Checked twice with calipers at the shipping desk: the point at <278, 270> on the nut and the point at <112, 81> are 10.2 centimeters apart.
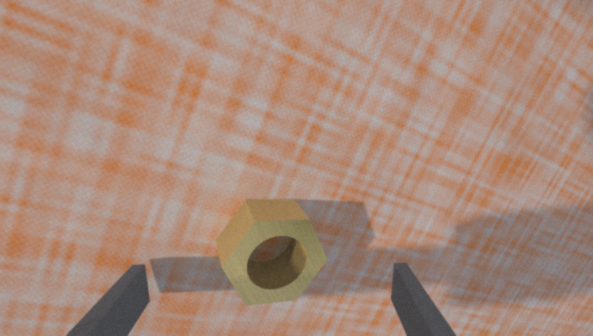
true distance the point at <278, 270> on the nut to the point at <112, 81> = 10.2 centimeters
